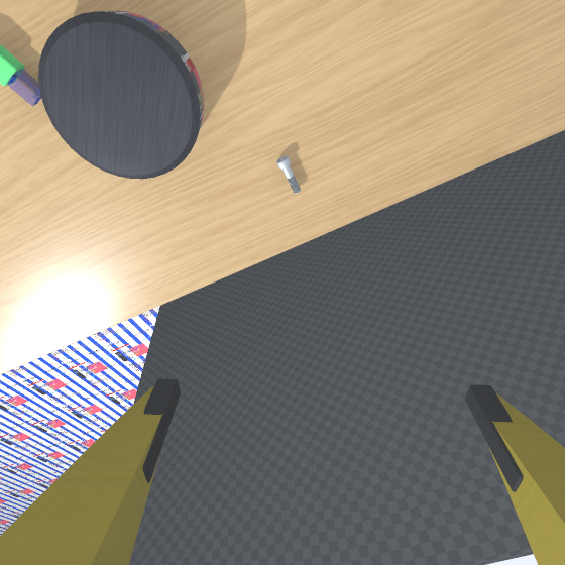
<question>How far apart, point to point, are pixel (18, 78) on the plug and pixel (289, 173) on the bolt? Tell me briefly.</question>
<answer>Looks like 17 cm.</answer>
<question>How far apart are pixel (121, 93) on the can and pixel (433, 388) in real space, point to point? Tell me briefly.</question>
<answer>They're about 53.6 cm apart.</answer>
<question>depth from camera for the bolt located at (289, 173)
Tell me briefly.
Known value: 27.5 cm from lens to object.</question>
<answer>27.5 cm, as you mentioned.</answer>
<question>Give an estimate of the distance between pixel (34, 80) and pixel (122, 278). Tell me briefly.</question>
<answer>16.3 cm</answer>
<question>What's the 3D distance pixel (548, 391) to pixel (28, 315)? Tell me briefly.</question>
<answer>It comes to 65.1 cm.</answer>
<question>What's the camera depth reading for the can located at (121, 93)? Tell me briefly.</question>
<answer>The camera is 20.7 cm from the can located at (121, 93).</answer>
